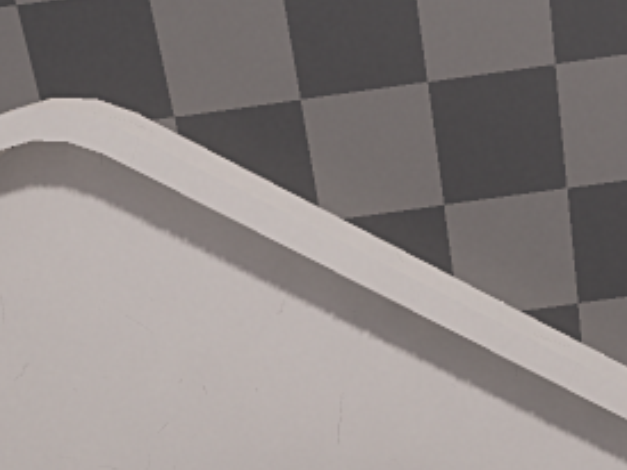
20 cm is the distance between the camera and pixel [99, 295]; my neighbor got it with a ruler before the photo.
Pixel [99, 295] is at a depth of 20 cm.
